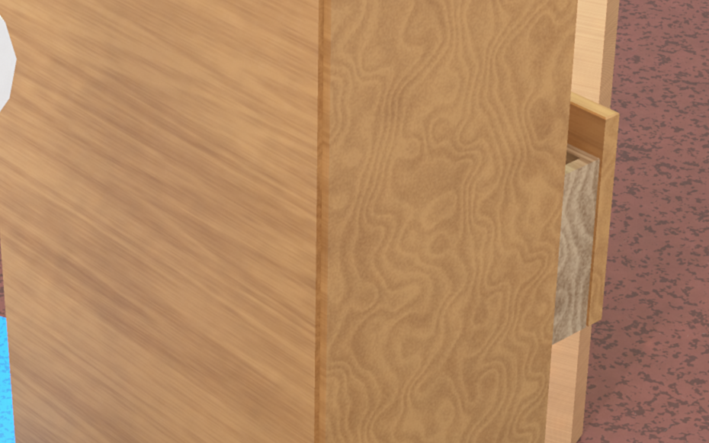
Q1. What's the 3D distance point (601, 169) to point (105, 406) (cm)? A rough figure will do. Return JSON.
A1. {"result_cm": 33}

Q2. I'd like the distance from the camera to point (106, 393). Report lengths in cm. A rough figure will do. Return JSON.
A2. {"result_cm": 133}

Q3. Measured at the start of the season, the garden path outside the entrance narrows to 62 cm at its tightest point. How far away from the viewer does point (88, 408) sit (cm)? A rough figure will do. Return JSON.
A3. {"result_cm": 135}

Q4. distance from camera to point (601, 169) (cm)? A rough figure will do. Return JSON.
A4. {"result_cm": 128}

